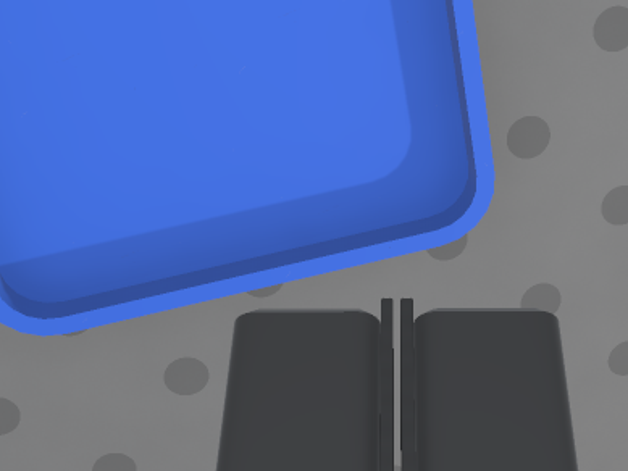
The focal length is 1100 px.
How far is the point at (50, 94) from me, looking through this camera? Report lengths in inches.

Approx. 12.8 inches.

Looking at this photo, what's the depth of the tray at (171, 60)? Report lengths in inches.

Approx. 12.8 inches.

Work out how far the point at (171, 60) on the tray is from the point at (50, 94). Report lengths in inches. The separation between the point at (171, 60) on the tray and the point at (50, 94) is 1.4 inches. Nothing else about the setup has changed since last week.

1.4 inches.

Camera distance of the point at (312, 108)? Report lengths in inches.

Approx. 13.2 inches.

